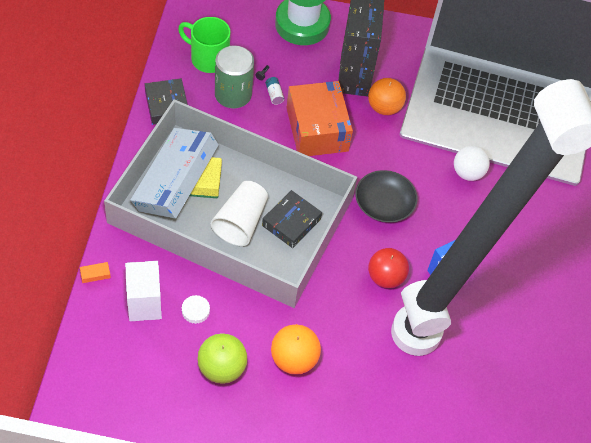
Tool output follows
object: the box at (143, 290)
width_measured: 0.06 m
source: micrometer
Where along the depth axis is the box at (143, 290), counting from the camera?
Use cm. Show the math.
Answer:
True size: about 6.0 cm (given)
Edges: (127, 292), (159, 290)
Size in pixels = sqrt((159 - 127)^2 + (292 - 290)^2) = 32 px
Focal length: about 1080 px
Depth = focal length * true size / size in pixels = 1080 * 6.0 / 32 = 202.5 cm
